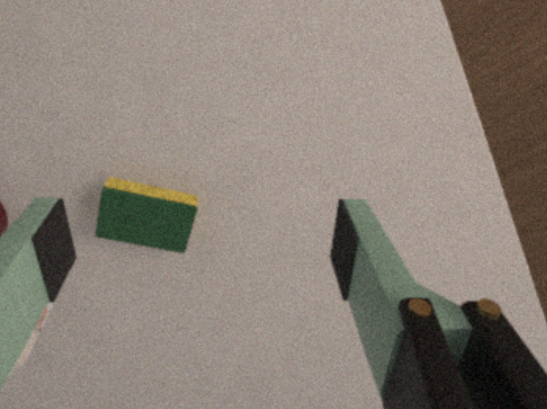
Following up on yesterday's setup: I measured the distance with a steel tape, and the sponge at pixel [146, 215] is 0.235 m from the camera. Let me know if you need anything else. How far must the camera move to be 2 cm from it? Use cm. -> 21.5
